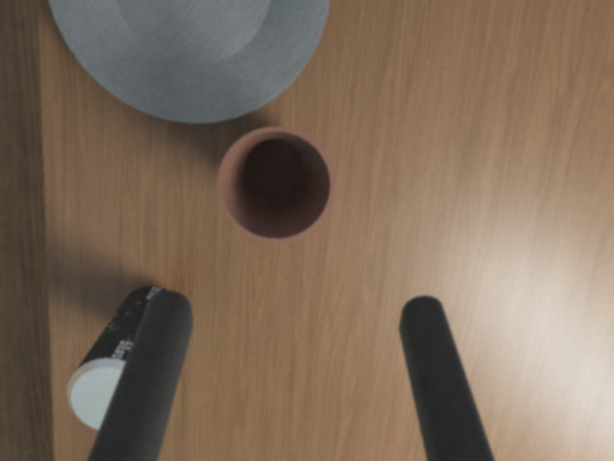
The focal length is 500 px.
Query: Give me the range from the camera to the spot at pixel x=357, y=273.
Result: roughly 45.1 centimetres
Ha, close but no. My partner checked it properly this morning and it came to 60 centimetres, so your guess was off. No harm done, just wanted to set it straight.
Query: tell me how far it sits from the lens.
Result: 60 centimetres
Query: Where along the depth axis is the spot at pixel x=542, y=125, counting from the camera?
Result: roughly 57.2 centimetres
